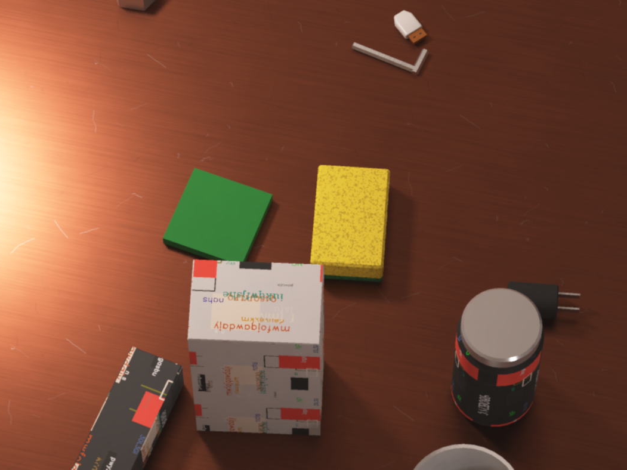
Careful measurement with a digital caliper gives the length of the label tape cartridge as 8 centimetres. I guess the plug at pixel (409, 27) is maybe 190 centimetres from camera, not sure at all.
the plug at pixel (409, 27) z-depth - 248 centimetres.
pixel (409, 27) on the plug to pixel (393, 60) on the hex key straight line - 3 centimetres.
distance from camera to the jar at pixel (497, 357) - 221 centimetres.
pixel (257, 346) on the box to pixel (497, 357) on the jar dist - 19 centimetres.
